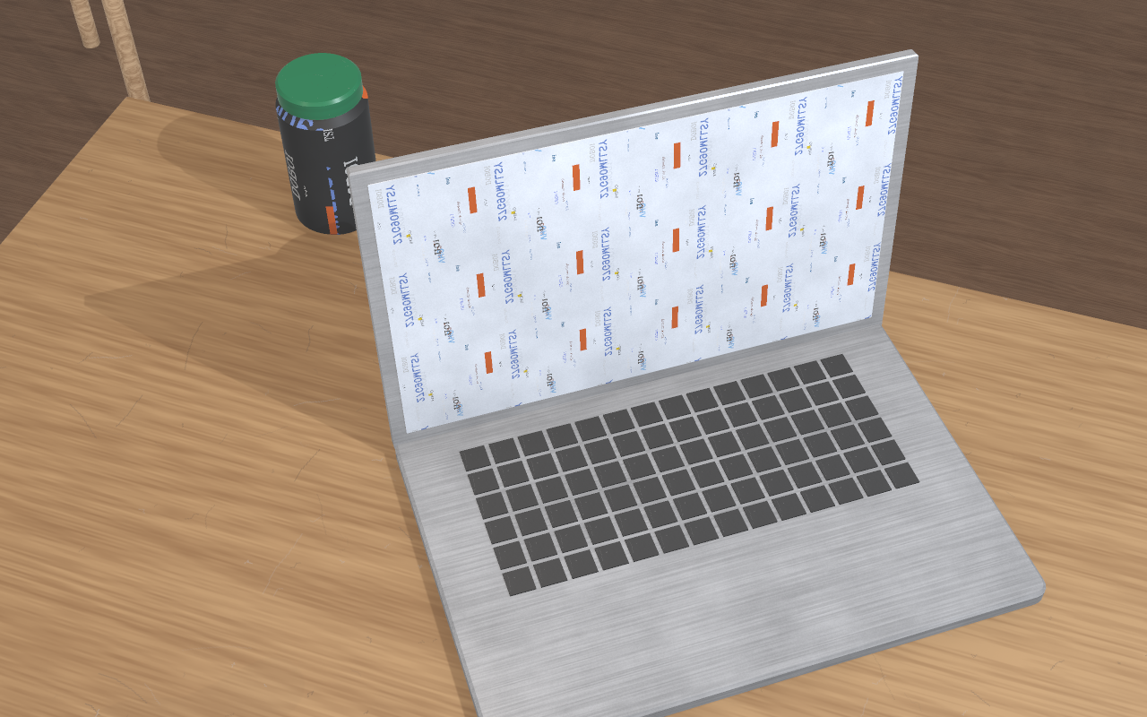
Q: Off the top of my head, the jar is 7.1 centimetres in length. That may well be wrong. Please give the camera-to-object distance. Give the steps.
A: Physical size: about 12.9 cm
Edge pixels: (314, 54), (340, 234)
Size in the image = sqrt((340 - 314)^2 + (234 - 54)^2) = 182 px
Focal length: about 1470 px
Depth = focal length * physical size / size in the image = 1470 * 12.9 / 182 = 104.2 cm
